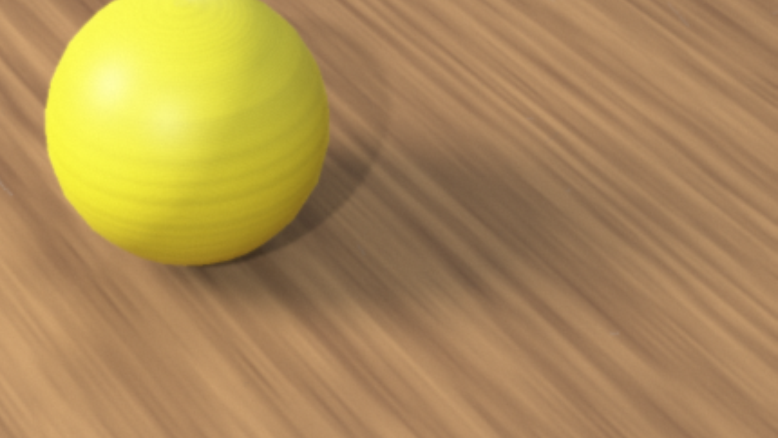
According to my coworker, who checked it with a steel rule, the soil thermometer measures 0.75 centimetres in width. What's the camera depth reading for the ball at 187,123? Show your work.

Actual size: about 6.5 cm
Edge pixels: (88, 23), (287, 223)
Size in the image = sqrt((287 - 88)^2 + (223 - 23)^2) = 282 px
Focal length: about 2240 px
Distance = focal length * actual size / size in the image = 2240 * 6.5 / 282 = 51.6 cm
